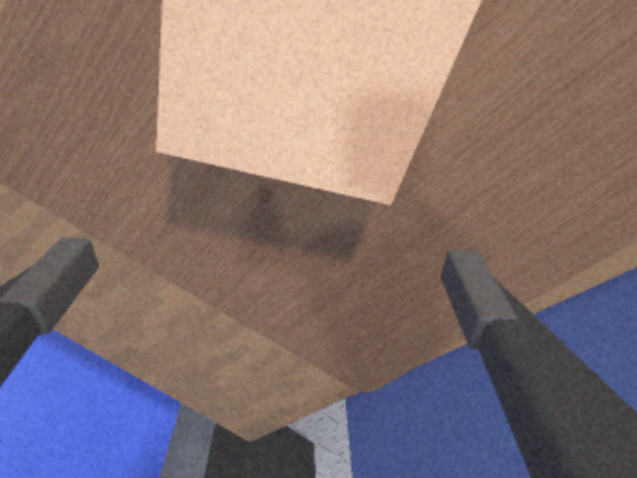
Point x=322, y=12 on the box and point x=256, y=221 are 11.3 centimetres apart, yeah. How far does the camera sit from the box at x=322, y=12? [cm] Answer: 12.2 cm
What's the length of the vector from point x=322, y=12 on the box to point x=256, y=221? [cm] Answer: 11.3 cm
